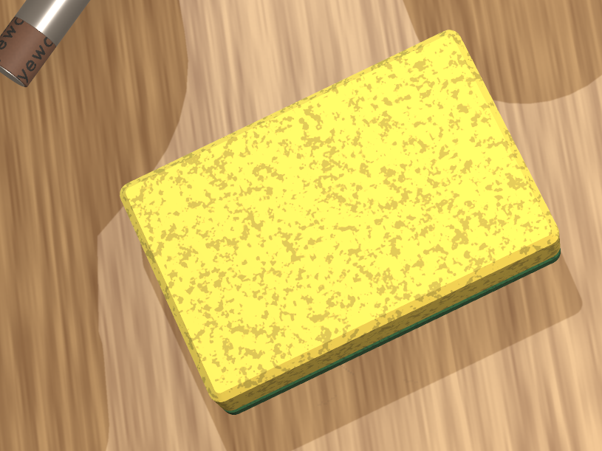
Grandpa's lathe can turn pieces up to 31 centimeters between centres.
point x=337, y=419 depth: 56.8 centimeters.
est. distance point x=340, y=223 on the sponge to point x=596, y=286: 7.1 centimeters.
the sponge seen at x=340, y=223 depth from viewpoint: 55.6 centimeters.
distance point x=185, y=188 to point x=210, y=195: 0.7 centimeters.
